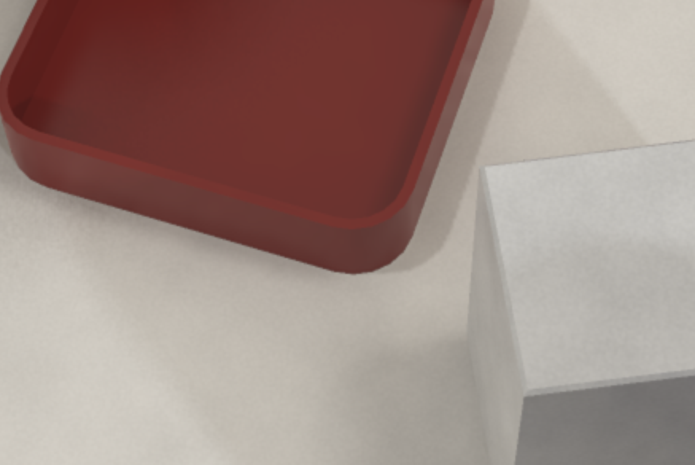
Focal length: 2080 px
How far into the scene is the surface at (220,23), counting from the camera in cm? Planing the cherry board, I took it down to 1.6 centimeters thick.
46
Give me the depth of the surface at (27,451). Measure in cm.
41.6
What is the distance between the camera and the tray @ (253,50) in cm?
45.7
